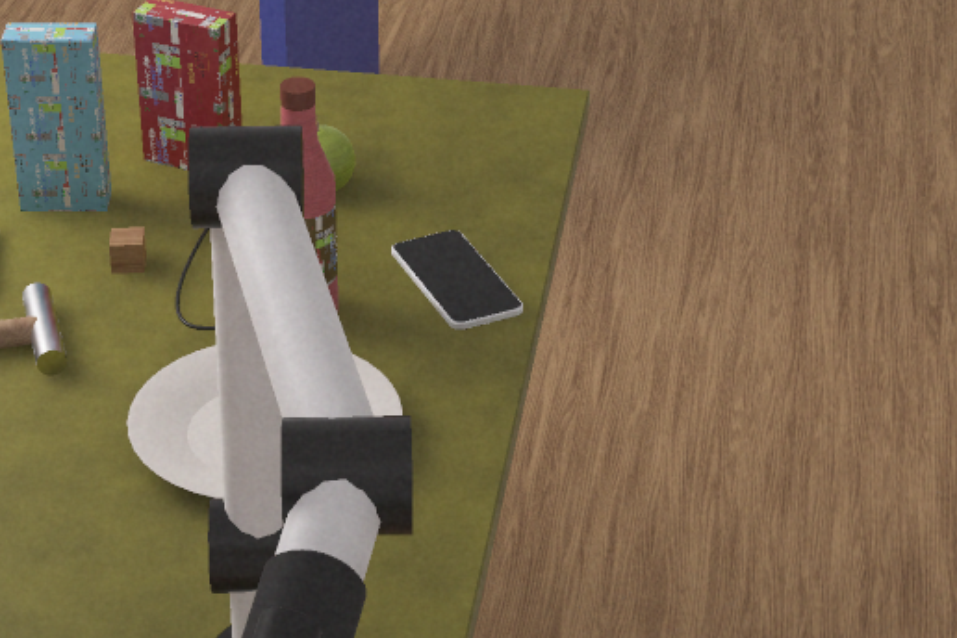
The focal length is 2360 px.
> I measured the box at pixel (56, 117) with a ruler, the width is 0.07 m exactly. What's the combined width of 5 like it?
0.35 m
